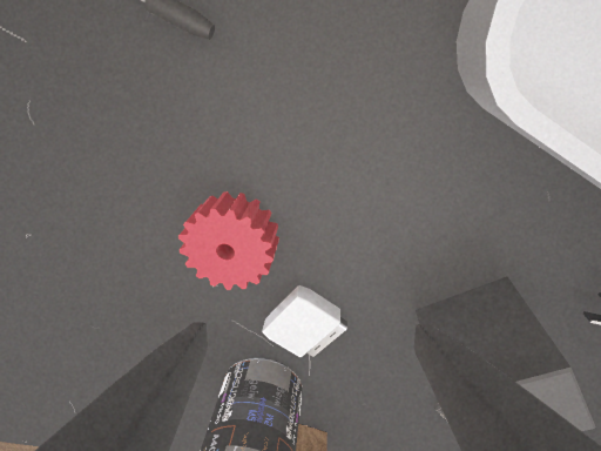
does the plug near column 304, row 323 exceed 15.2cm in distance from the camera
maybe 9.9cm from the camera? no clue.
yes
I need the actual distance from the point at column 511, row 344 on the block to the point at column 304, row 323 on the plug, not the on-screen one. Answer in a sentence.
It comes to 9.8cm.
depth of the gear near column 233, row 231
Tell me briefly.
Depth: 15.5cm.
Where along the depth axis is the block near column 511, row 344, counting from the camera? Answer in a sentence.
I'd estimate 14.4cm.
